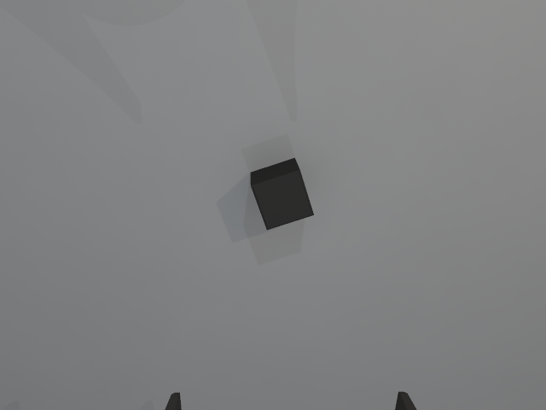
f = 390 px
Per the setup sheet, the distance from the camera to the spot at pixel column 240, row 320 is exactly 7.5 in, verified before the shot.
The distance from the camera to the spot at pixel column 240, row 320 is 7.5 in.
